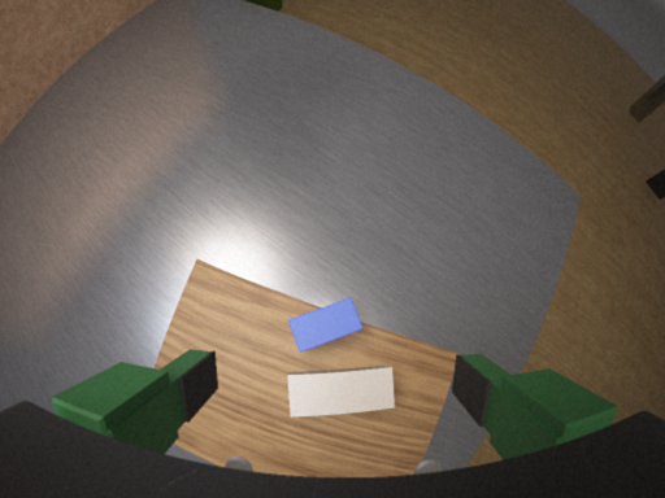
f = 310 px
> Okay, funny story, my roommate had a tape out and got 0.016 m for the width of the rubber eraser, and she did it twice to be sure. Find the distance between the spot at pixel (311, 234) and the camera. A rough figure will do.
That's 0.34 m.
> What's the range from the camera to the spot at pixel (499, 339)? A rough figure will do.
Close to 0.32 m.
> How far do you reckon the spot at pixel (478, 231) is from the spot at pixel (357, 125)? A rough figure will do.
It's about 0.2 m.
